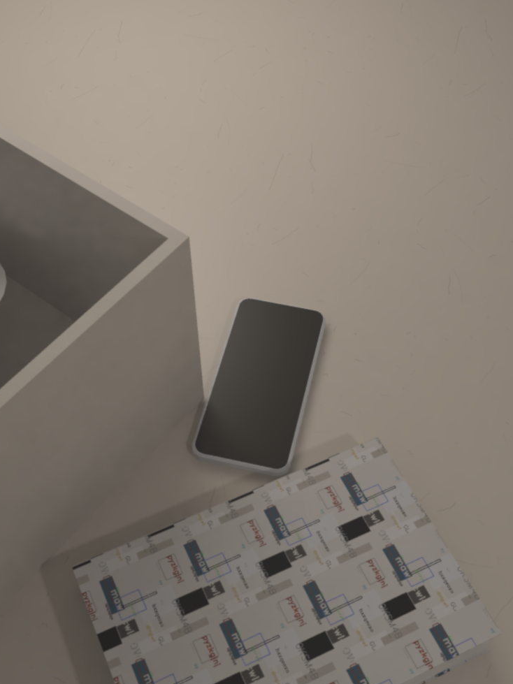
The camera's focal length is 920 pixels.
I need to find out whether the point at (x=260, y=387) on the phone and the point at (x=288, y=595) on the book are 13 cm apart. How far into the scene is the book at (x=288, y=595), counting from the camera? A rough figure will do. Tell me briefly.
Estimated at 54 cm.

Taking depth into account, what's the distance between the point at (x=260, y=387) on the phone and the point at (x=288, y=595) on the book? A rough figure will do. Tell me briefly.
roughly 16 cm

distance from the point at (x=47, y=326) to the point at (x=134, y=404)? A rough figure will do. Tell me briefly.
The distance is about 15 cm.

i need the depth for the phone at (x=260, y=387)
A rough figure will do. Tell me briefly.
Approximately 65 cm.

